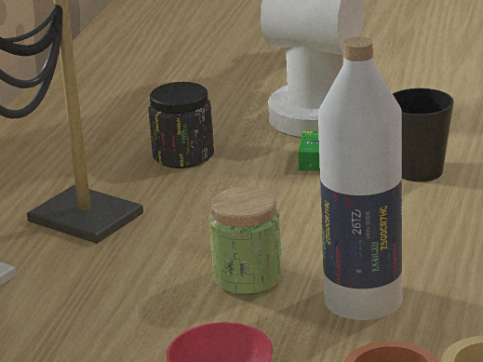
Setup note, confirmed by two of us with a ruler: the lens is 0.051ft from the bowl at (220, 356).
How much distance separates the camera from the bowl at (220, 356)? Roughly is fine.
I think there's been a mix-up: it looks like 5ft, not 0.051ft.

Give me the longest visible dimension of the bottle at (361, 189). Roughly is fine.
1ft

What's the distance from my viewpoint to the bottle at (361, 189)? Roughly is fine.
5ft

